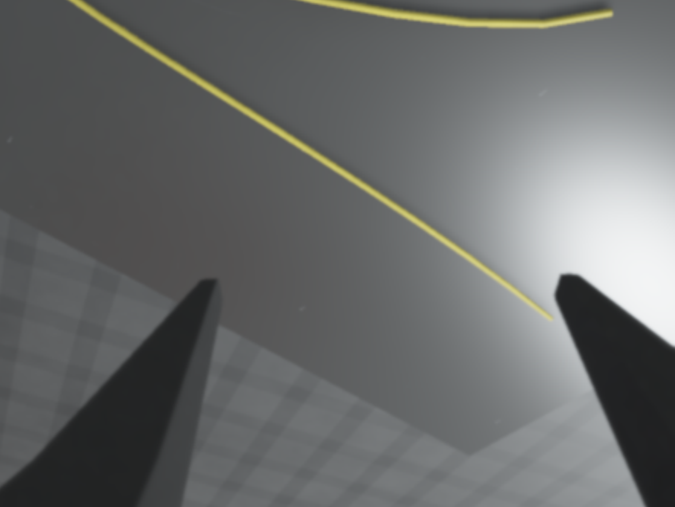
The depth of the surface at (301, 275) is 12 in.
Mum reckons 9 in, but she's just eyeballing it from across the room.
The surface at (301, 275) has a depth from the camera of 12 in.
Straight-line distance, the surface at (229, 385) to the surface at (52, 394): 5 in.
